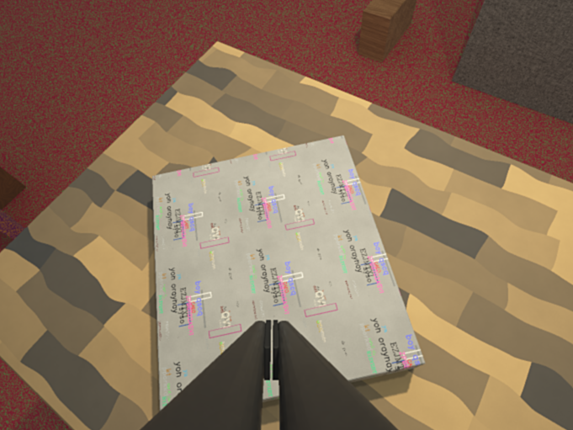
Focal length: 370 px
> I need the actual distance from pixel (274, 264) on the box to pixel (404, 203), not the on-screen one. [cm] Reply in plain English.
~17.8 cm
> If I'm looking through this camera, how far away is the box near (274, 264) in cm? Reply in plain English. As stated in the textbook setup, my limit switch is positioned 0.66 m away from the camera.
37.2 cm.
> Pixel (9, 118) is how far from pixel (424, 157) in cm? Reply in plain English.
approx 203.7 cm
